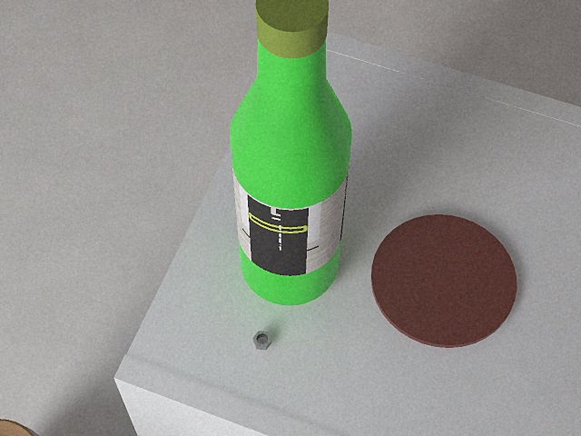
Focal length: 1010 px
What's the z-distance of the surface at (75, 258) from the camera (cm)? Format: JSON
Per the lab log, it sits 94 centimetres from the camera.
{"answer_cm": 94}
